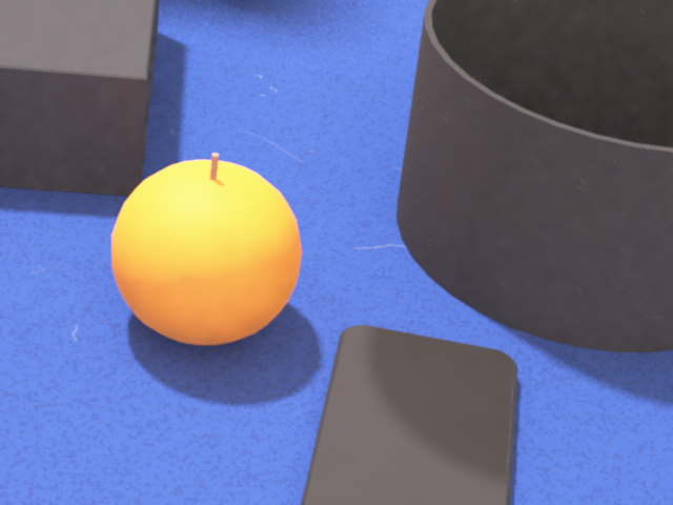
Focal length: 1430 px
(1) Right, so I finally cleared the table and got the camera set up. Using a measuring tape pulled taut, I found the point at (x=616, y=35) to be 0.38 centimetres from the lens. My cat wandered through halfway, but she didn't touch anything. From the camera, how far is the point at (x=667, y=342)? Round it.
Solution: approximately 57 centimetres
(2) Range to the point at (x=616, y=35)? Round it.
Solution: 0.38 centimetres can't be right. It looks like about 67 centimetres.
